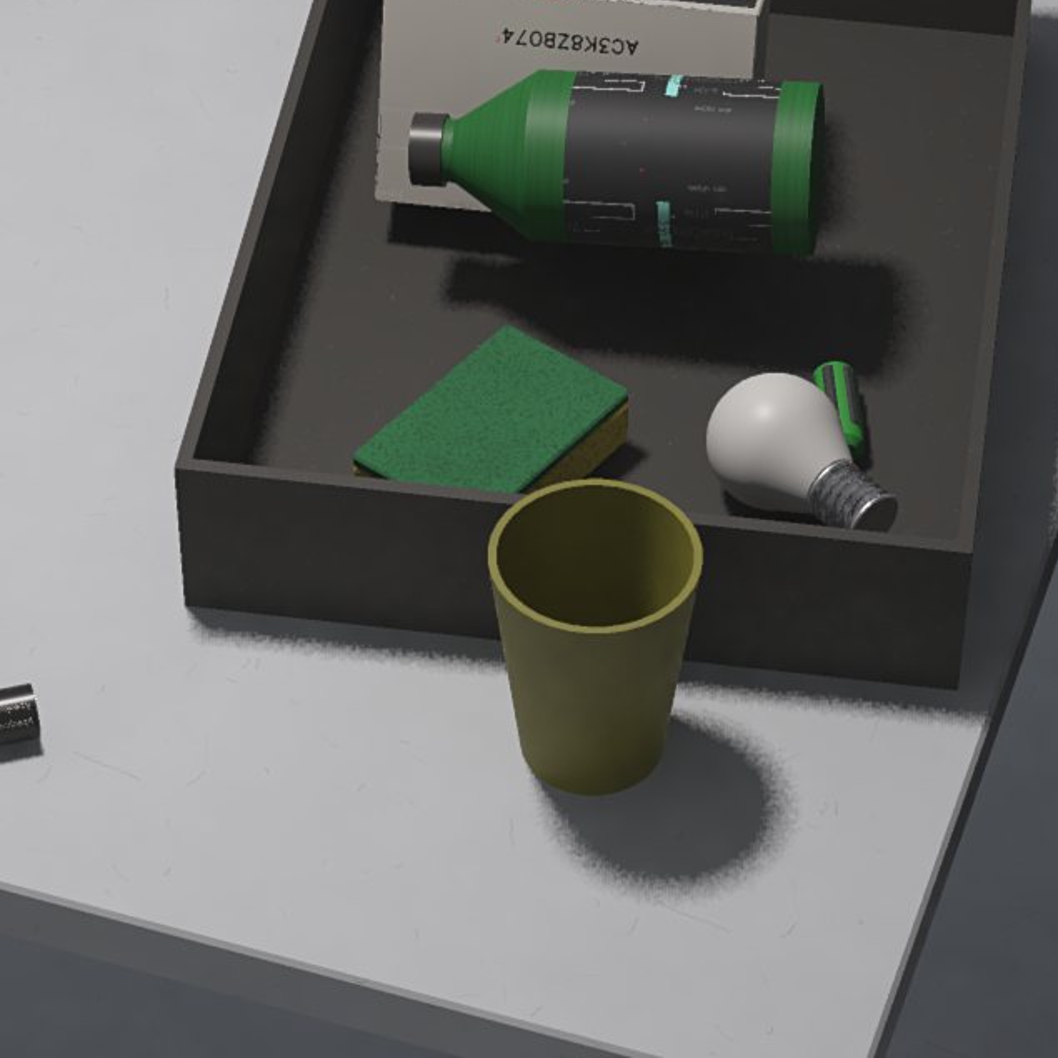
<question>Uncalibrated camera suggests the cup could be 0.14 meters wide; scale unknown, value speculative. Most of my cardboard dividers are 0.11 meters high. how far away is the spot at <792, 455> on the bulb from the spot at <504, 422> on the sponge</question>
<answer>roughly 0.12 meters</answer>
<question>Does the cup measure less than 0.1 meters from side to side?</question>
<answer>yes</answer>
